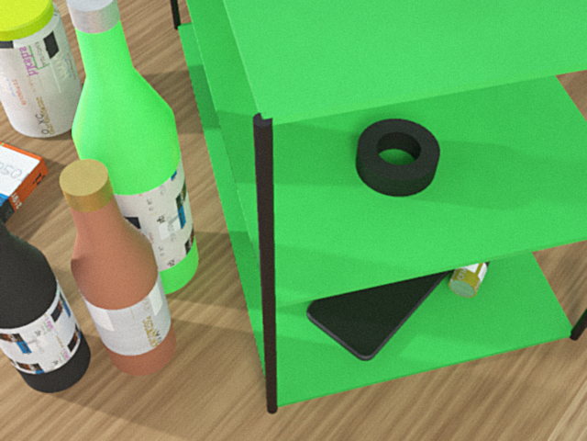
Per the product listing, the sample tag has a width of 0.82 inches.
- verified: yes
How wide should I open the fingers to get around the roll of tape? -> Probably around 2.3 inches.
